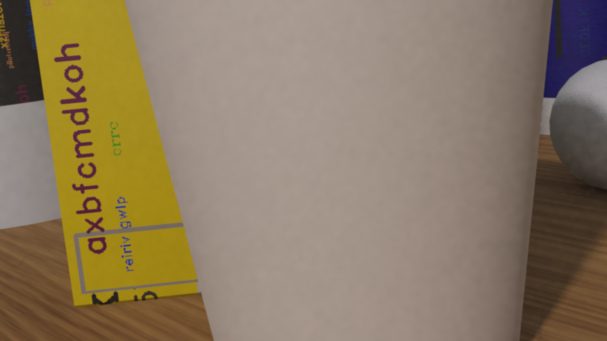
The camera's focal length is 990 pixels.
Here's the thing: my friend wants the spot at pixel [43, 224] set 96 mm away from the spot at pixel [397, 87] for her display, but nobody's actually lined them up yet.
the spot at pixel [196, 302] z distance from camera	236 mm
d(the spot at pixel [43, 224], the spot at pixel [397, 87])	205 mm
